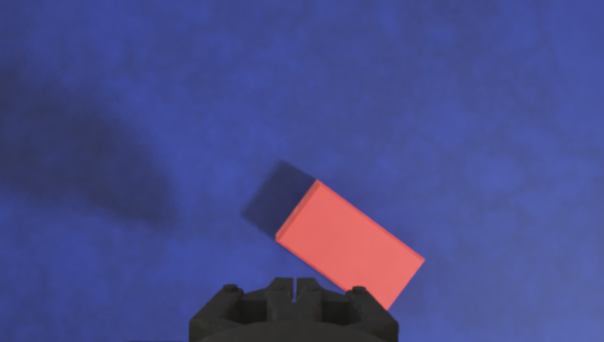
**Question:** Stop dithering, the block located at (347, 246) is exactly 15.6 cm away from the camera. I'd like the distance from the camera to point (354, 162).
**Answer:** 16.8 cm.

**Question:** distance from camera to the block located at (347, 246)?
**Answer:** 15.6 cm.

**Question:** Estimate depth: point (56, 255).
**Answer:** 16.5 cm.

